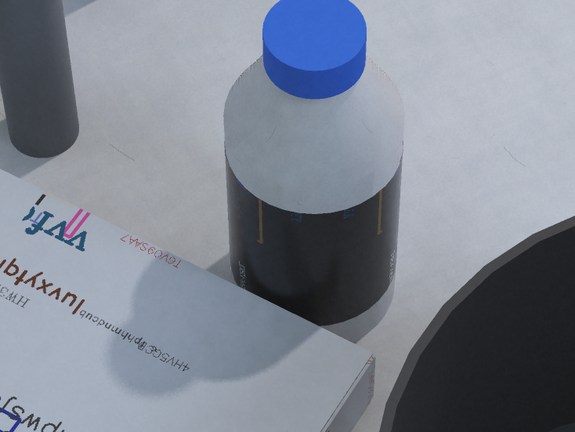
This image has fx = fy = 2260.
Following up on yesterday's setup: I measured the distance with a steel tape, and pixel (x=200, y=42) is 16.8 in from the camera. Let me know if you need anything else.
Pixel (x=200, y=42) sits 16.8 in from the camera.
